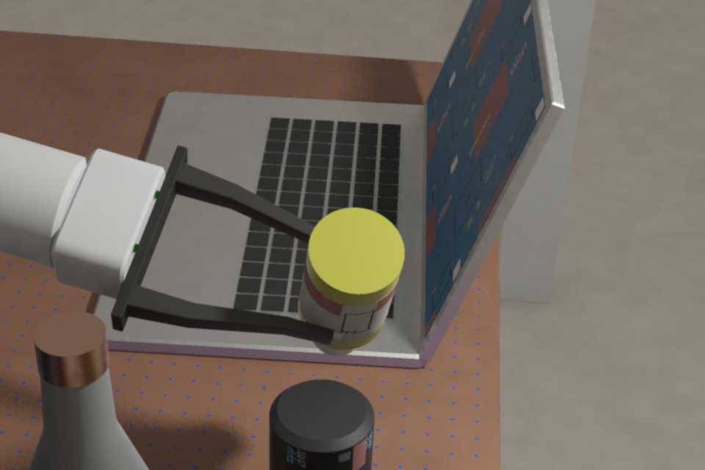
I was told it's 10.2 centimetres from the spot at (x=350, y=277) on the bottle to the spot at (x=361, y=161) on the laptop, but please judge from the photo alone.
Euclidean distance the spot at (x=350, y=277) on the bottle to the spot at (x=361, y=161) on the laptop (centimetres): 42.7
